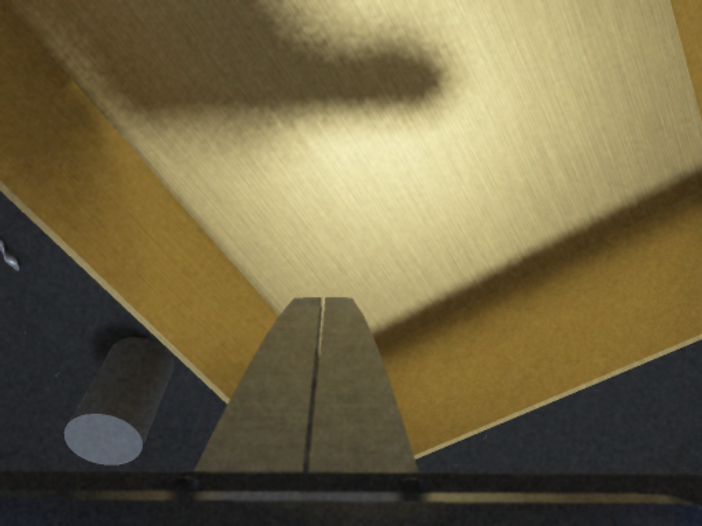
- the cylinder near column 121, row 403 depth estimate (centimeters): 23.4
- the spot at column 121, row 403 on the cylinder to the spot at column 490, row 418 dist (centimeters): 16.4
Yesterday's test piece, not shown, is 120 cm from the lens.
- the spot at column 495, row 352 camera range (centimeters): 22.8
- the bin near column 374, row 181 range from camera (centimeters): 22.7
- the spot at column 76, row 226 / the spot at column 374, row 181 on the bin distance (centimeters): 12
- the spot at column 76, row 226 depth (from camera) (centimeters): 16.3
